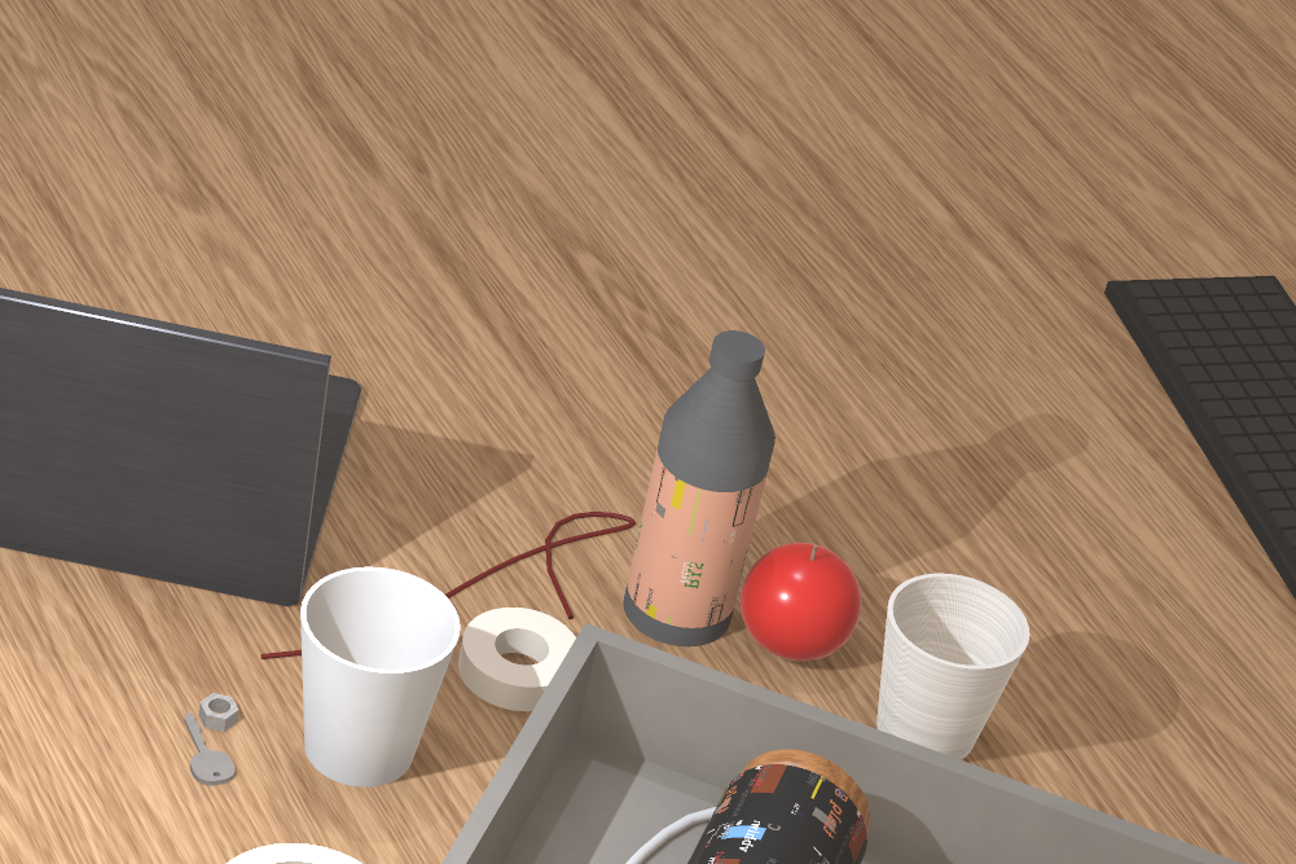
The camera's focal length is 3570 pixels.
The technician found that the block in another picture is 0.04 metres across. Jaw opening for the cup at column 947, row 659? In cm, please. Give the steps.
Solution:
Depth ≈ 203.1 cm
Opposite edges: (884, 639), (1006, 683)
Apparent span = √((1006 - 884)² + (683 - 639)²) = 130 px
Actual span = depth · apparent span / focal length = 203.1 · 130 / 3570 = 7.4 cm
